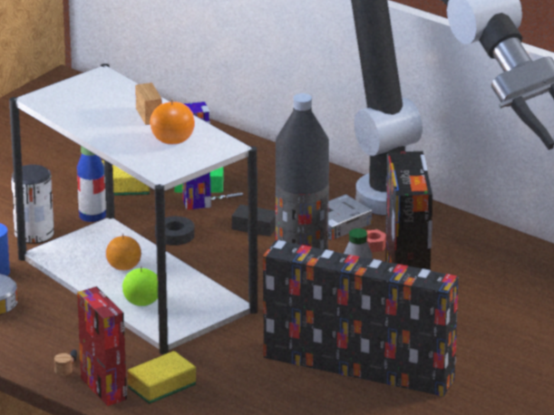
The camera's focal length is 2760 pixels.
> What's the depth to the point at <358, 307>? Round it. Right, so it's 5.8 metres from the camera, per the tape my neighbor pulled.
5.8 metres
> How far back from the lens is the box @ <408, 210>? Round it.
6 metres
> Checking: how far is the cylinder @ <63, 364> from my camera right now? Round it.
5.9 metres
